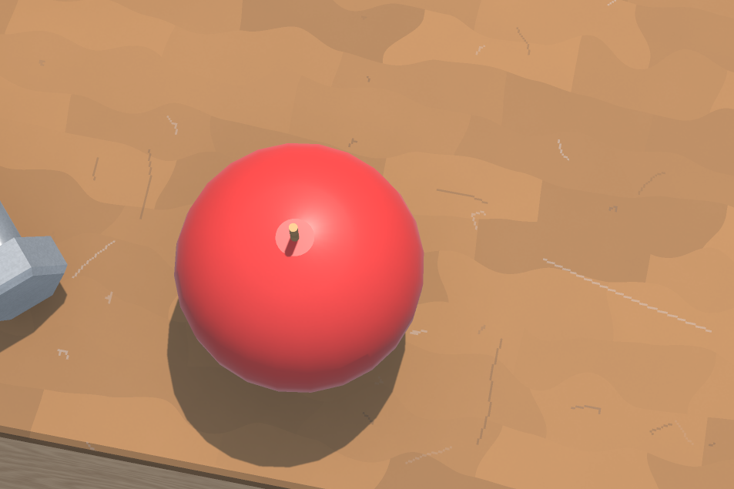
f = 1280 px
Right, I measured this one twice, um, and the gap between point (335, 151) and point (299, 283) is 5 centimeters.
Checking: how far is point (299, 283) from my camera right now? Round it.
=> 37 centimeters
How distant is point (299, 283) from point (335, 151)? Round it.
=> 5 centimeters
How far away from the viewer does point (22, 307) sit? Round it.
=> 43 centimeters
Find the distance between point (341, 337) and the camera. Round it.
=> 37 centimeters
